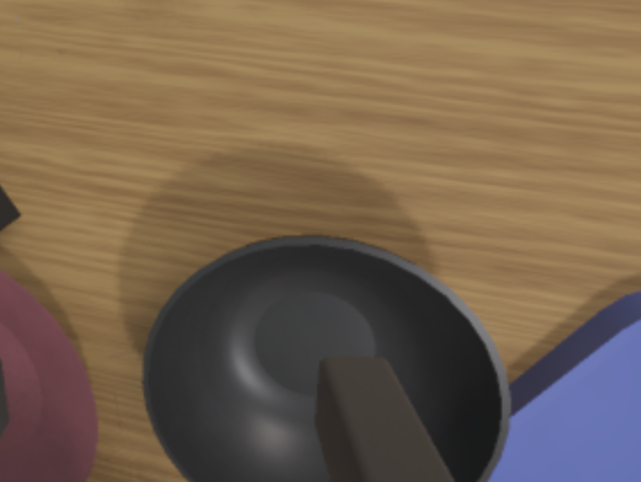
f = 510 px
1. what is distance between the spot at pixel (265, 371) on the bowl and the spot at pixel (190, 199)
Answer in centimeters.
9.8 cm
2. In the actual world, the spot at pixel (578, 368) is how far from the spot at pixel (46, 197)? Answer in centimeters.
25.9 cm
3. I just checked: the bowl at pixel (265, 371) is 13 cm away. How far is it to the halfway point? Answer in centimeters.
6.5 cm
